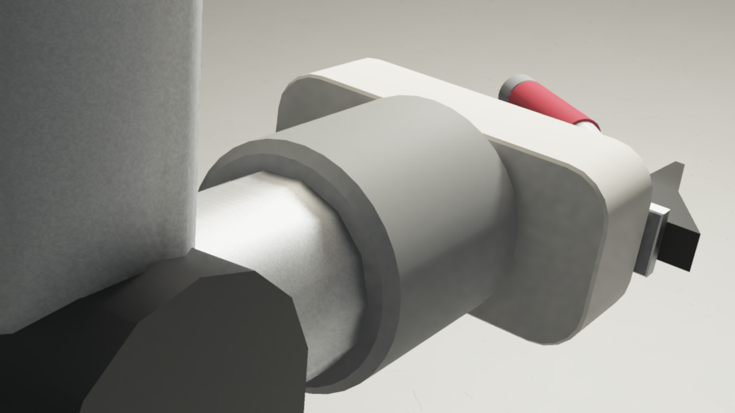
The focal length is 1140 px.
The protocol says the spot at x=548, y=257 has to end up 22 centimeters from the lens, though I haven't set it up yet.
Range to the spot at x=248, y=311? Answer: It's 20.8 centimeters away.
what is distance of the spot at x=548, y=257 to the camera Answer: About 30.9 centimeters.
